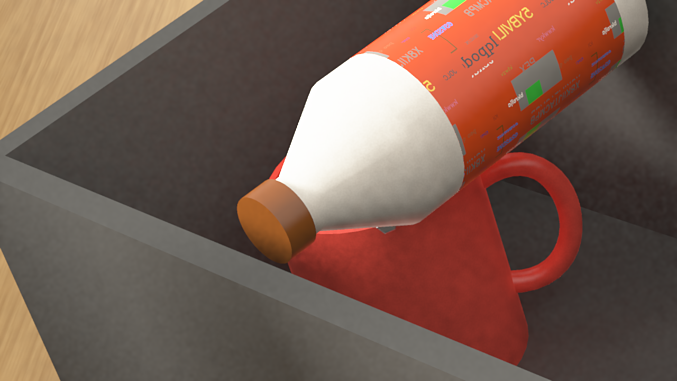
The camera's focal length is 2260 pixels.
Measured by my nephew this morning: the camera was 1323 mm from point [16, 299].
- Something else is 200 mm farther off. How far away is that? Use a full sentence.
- That would be 1523 mm.
